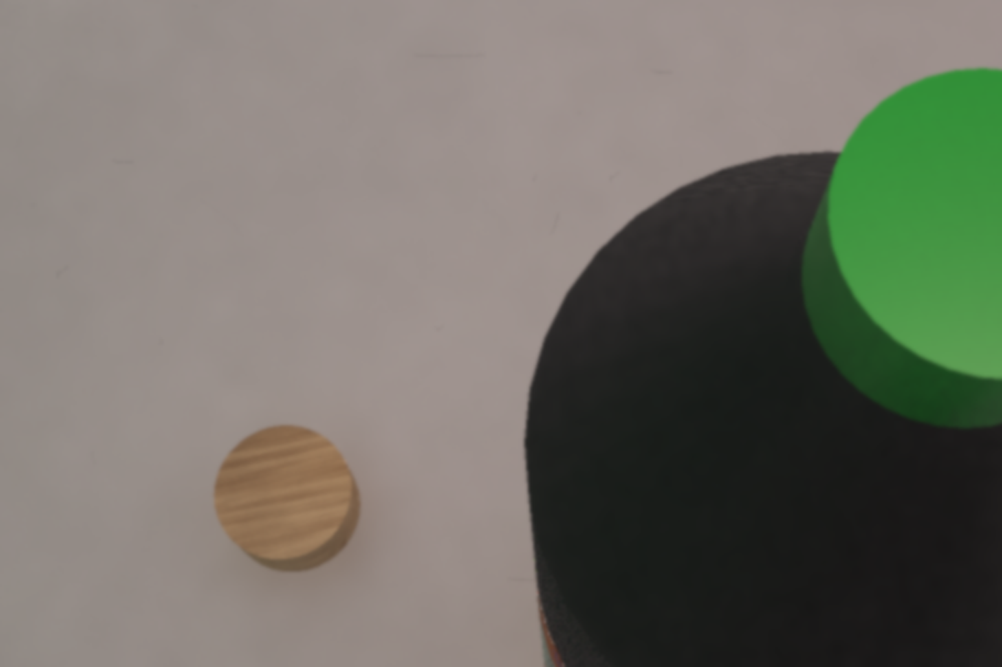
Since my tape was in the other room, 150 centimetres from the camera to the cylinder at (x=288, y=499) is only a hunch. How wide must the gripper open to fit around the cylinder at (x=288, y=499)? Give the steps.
Distance from the camera ≈ 43.0 cm
Edge pixels: (236, 446), (340, 550)
Span in pixels = √((340 − 236)² + (550 − 446)²) = 147 px
Focal length ≈ 1550 px
Real span = distance from the camera × span in pixels / focal length = 43.0 × 147 / 1550 = 4.1 cm
